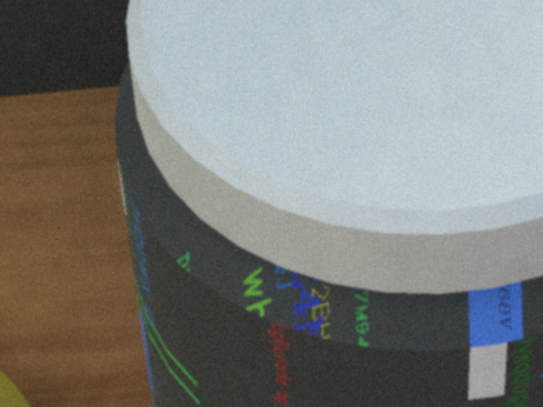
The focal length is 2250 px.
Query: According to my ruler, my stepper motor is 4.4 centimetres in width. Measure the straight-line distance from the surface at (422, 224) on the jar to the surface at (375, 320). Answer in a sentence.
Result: The distance from the surface at (422, 224) on the jar to the surface at (375, 320) is 1.7 centimetres.
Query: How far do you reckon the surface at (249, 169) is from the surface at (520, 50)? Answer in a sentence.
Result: The straight-line distance between the surface at (249, 169) and the surface at (520, 50) is 3.8 centimetres.
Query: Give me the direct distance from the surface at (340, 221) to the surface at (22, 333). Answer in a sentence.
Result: The vector from the surface at (340, 221) to the surface at (22, 333) has a length of 12.7 centimetres.
